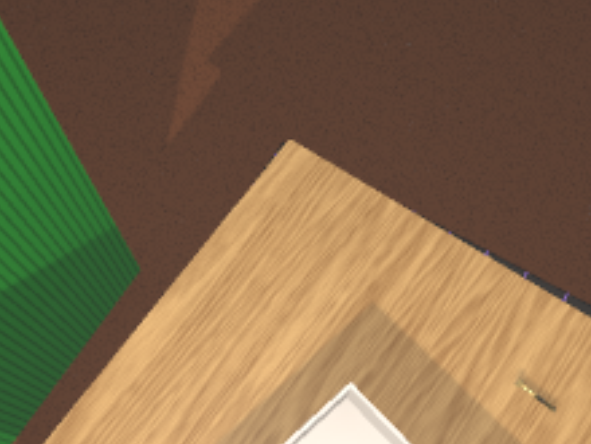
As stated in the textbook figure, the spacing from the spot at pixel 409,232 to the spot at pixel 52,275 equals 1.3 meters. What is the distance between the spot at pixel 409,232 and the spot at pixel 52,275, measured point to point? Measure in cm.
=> 130
